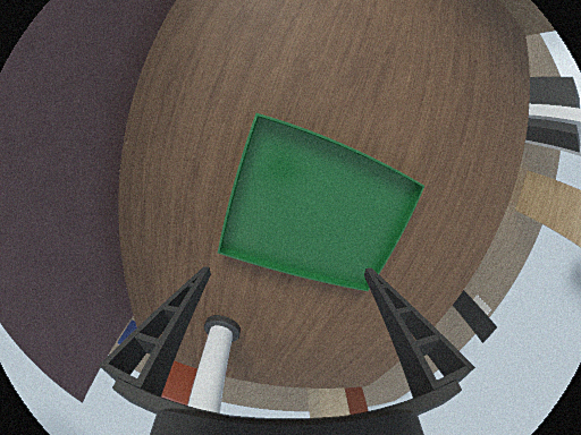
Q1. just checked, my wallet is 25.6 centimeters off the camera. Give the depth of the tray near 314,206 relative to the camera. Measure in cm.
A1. Roughly 32.2 cm

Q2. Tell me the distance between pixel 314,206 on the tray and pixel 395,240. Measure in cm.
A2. Roughly 16.7 cm

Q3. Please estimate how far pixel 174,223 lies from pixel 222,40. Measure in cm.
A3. Roughly 32.9 cm

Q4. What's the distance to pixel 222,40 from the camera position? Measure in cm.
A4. Roughly 22 cm

